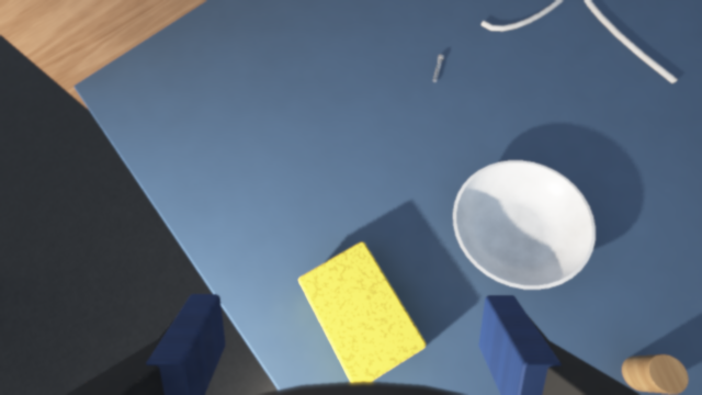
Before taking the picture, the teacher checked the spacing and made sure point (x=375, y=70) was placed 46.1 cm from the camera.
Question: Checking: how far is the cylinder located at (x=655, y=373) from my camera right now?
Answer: The camera is 28.8 cm from the cylinder located at (x=655, y=373).

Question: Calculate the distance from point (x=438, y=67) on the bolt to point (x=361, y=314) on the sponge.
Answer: Straight line: 27.9 cm.

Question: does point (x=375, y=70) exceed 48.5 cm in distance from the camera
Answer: No.

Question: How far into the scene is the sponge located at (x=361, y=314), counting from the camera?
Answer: It's 32.9 cm away.

